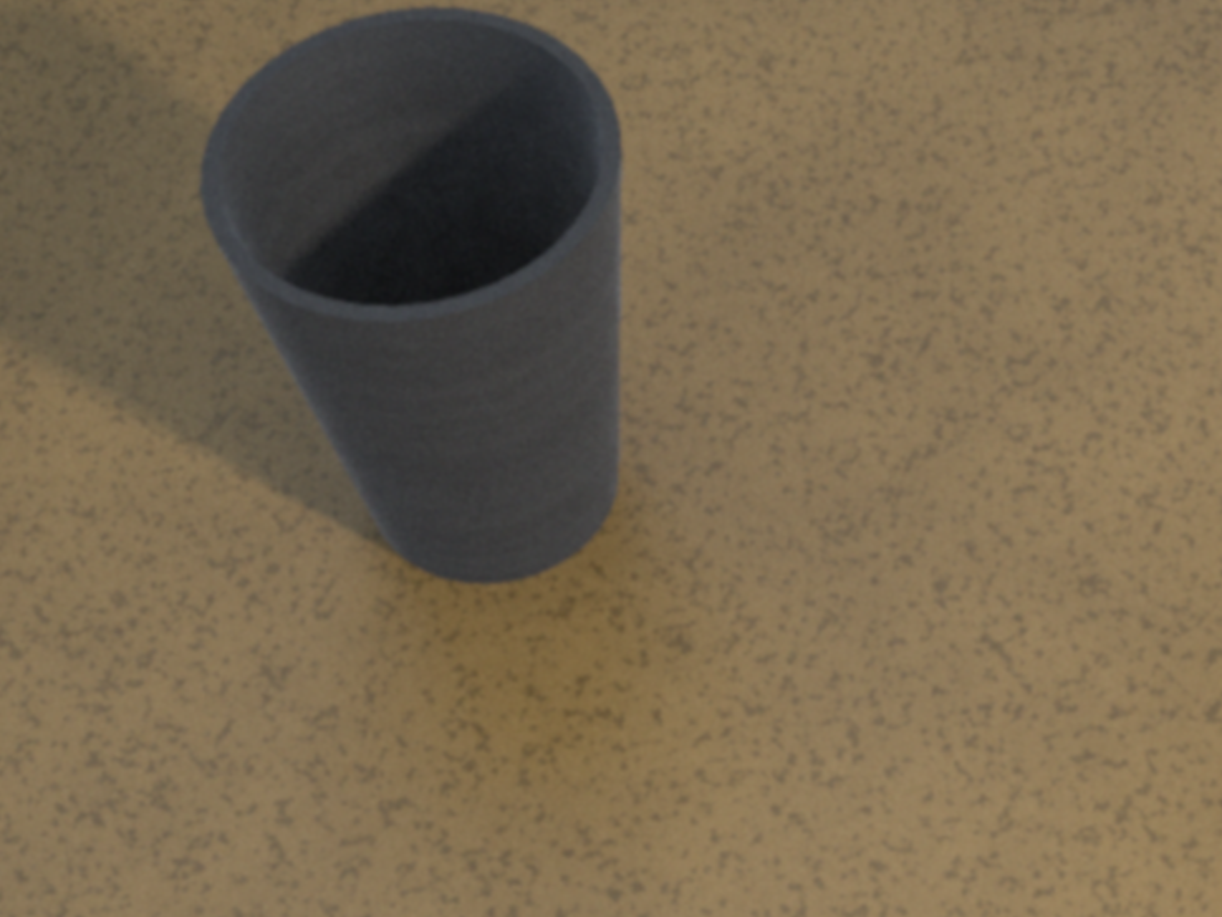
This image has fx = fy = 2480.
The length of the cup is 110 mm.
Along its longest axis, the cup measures 110 mm.
